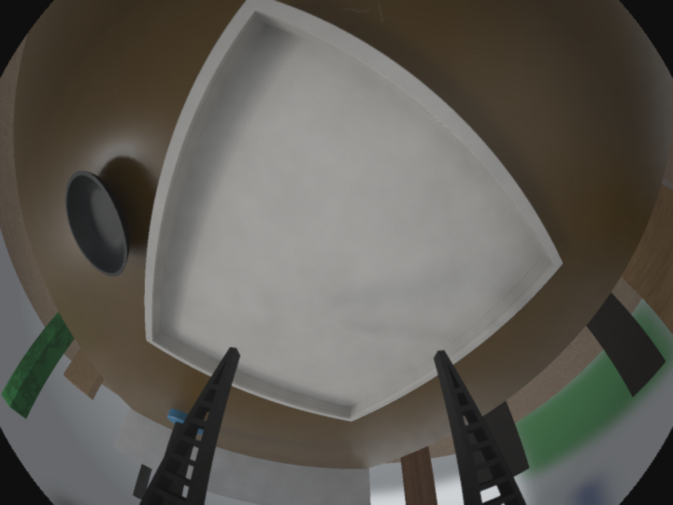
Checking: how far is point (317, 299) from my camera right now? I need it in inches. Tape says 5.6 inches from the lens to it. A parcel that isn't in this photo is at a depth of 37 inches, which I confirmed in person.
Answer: 5.6 inches.
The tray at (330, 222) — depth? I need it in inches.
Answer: About 4.6 inches.
